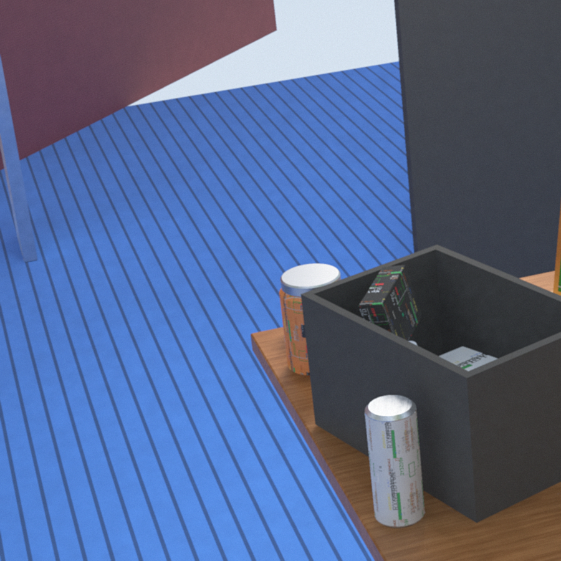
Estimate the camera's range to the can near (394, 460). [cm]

160

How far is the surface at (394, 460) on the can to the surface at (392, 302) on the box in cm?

23

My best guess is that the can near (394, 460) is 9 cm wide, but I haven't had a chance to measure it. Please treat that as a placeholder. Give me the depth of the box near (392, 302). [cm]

176

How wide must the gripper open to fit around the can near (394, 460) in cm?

5

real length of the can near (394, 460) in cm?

14

